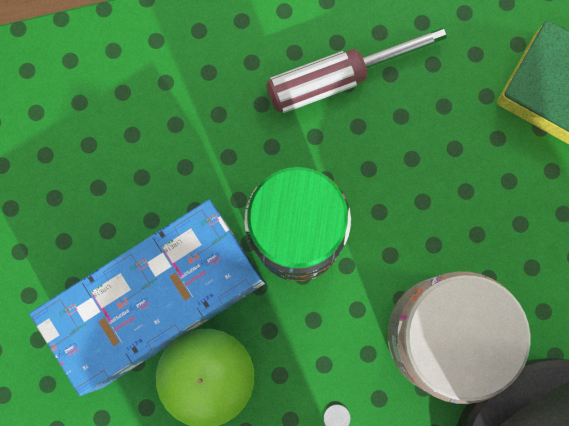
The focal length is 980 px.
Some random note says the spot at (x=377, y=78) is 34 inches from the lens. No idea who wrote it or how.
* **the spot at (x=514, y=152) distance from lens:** 27.4 inches
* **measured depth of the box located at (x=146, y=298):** 24.3 inches
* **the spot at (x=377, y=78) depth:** 27.7 inches
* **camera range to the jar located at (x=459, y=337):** 23.1 inches
